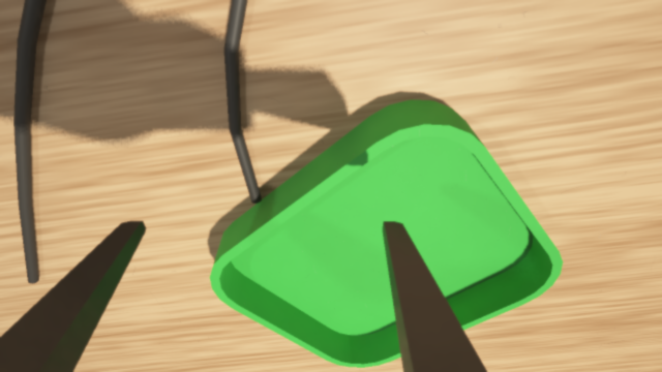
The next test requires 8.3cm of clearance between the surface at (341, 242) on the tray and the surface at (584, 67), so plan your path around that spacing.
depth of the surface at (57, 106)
15.3cm
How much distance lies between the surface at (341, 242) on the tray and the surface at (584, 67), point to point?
14.1cm
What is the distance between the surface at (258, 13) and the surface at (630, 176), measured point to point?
19.9cm
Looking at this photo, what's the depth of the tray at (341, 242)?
20.2cm
